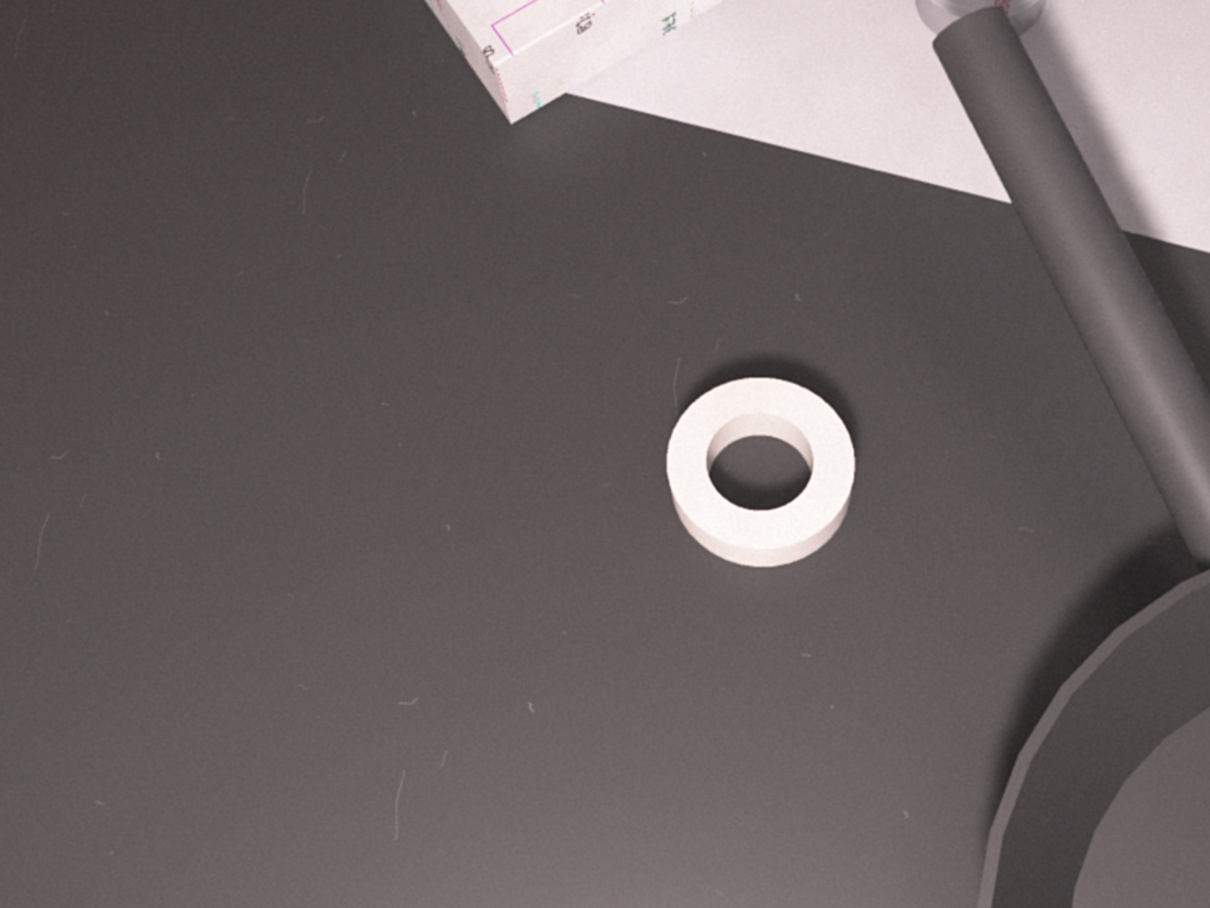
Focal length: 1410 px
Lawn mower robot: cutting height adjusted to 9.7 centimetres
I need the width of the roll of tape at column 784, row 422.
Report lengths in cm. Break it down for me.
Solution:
Distance from the camera: about 42.6 cm
Endpoints: (668, 472), (852, 472)
Size in the image = 852 - 668 = 184 px
Actual size = distance from the camera * size in the image / focal length = 42.6 * 184 / 1410 = 5.6 cm
